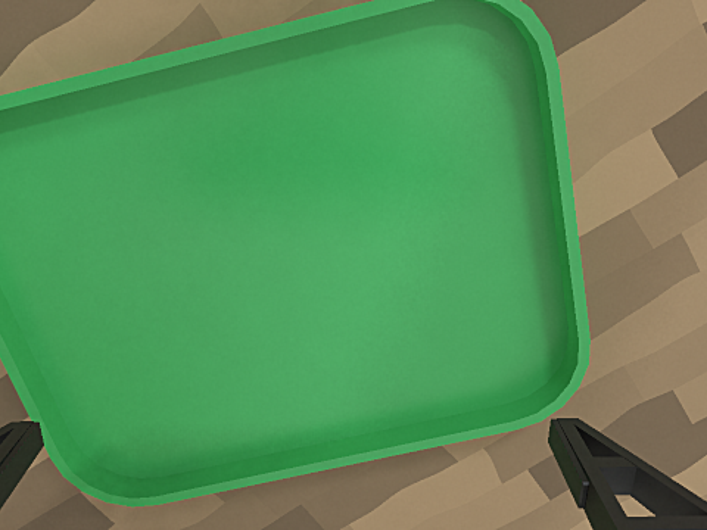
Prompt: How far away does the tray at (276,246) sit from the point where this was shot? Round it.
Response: 0.2 m

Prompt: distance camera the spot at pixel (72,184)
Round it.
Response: 0.2 m

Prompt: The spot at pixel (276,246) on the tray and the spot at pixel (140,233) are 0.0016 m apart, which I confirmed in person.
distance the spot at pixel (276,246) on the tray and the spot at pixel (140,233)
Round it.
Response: Roughly 0.04 m. The 0.0016 m figure must have the wrong number or unit.

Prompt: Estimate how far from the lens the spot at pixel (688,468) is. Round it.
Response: 0.24 m

